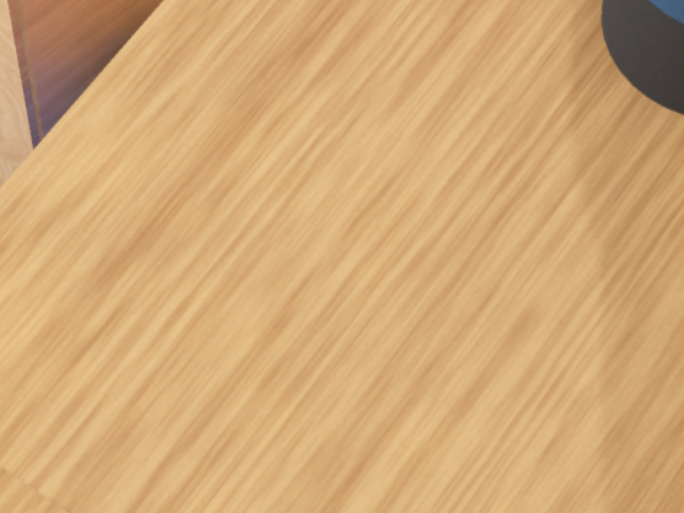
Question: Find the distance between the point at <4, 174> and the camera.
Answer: Along the camera's viewing axis, the point at <4, 174> is 44.9 inches out.

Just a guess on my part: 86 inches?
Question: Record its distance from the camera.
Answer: The point at <4, 174> has a depth from the camera of 44.9 inches.

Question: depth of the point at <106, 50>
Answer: Seen from the camera, the point at <106, 50> lies at a depth of 41.8 inches.

